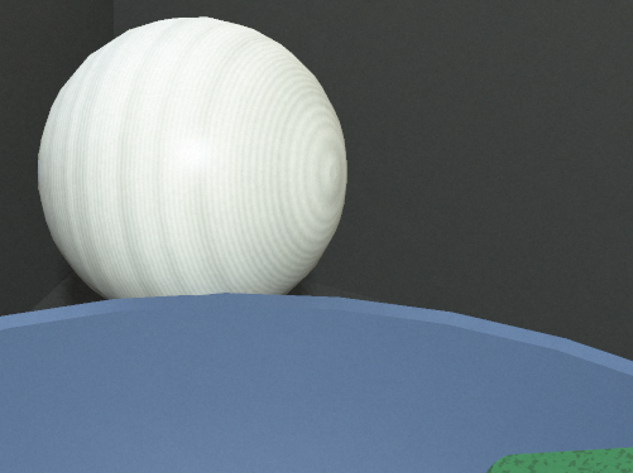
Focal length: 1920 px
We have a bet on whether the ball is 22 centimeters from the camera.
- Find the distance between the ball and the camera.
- 24.5 centimeters
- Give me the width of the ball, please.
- 4.1 centimeters
